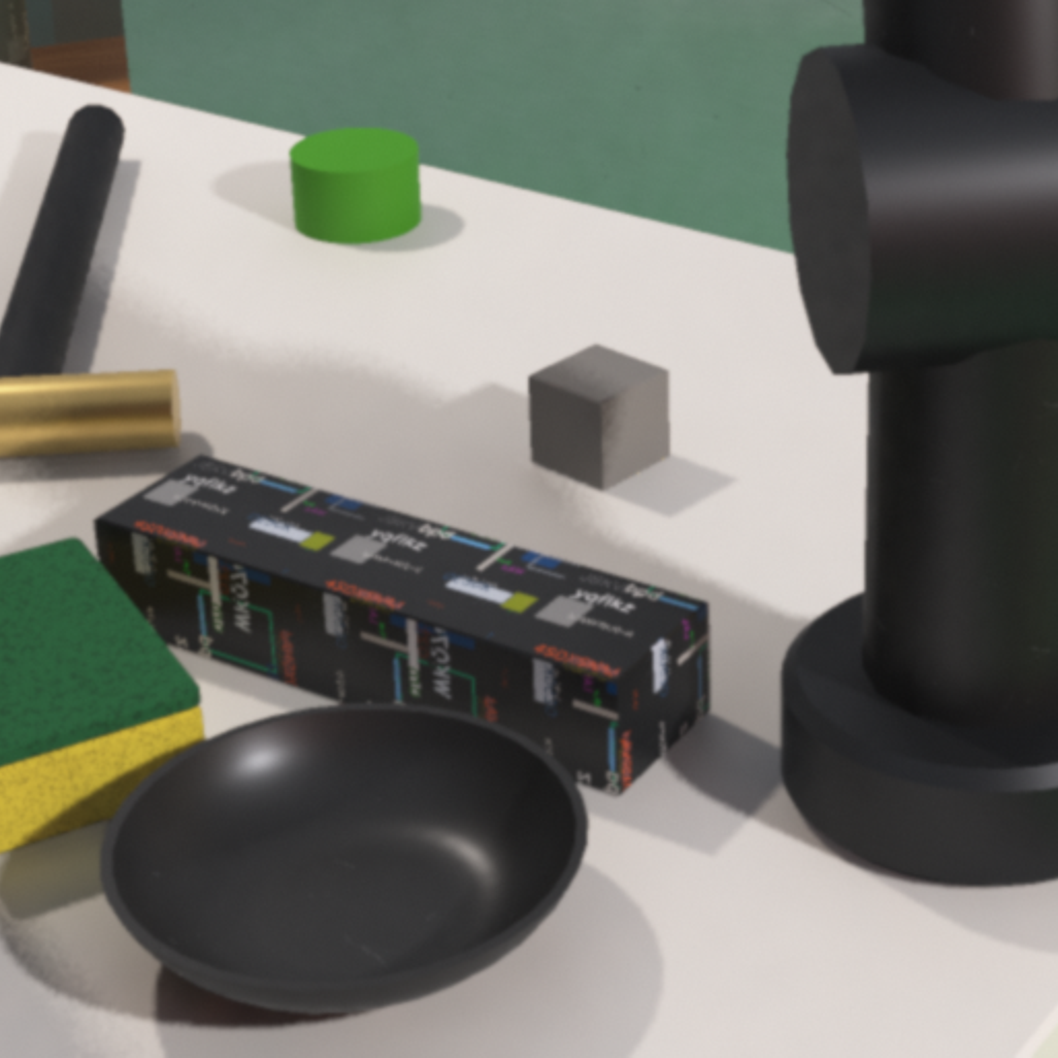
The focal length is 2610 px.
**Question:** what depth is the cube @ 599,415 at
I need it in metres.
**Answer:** It's 0.836 m away.

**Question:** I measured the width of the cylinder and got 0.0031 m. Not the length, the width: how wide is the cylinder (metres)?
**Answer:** Roughly 0.051 m. The 0.0031 m figure must have the wrong number or unit.

